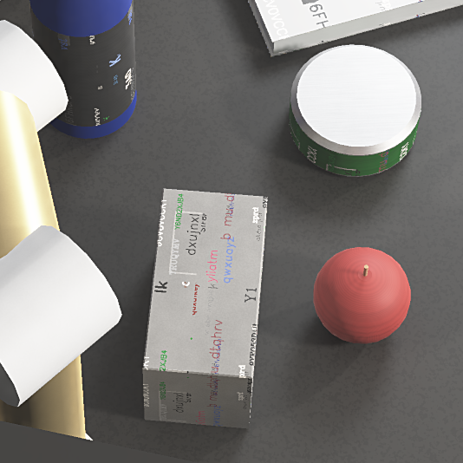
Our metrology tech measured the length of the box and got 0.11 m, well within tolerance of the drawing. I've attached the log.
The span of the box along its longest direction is 0.11 m.
